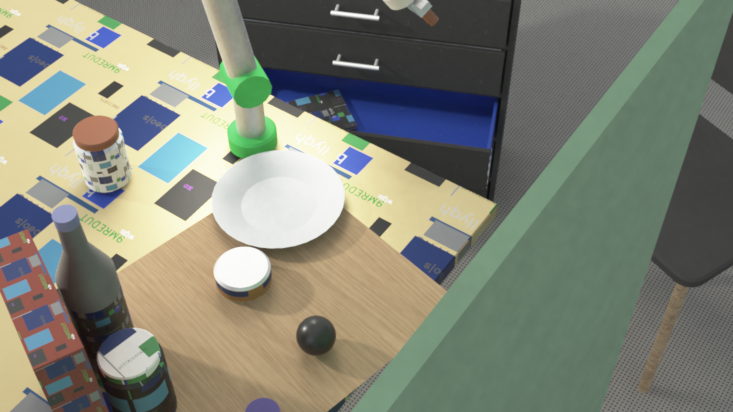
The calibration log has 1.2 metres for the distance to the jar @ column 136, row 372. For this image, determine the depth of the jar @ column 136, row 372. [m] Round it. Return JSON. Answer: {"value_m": 1.2}
